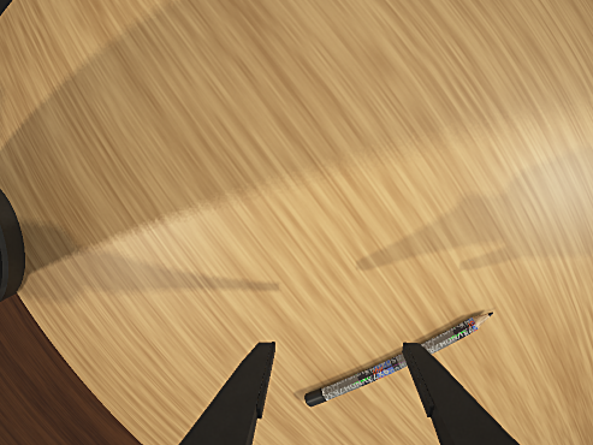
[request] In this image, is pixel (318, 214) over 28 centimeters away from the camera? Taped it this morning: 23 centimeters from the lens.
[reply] No.
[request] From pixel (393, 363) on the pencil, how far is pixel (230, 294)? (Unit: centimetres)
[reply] 12 centimeters.
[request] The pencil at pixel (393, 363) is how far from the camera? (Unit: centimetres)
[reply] 24 centimeters.
